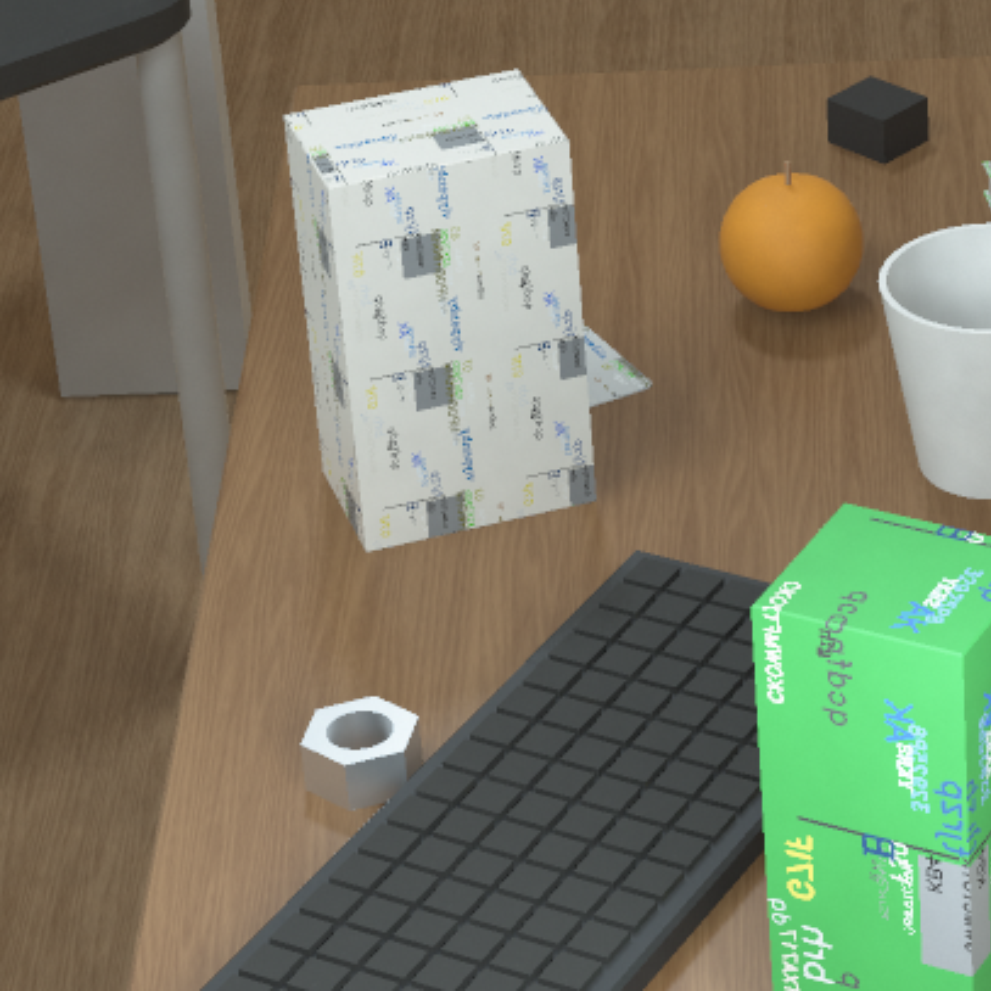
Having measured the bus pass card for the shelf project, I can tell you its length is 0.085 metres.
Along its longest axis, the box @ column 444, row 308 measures 0.17 metres.
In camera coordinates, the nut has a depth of 1.68 metres.
